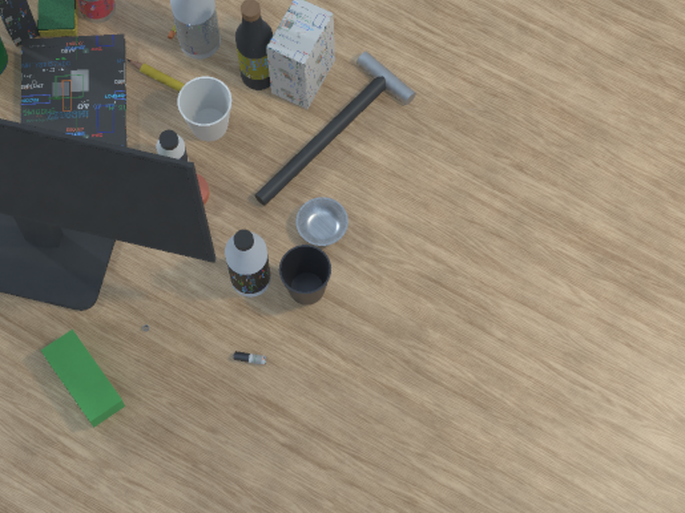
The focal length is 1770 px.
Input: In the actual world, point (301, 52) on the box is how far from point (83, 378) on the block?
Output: Around 0.61 m
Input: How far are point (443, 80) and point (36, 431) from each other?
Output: Around 0.87 m
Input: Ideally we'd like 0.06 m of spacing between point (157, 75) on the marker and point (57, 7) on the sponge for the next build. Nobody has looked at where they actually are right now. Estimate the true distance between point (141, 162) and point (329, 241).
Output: Around 0.54 m
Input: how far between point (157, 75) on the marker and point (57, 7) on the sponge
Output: Around 0.21 m
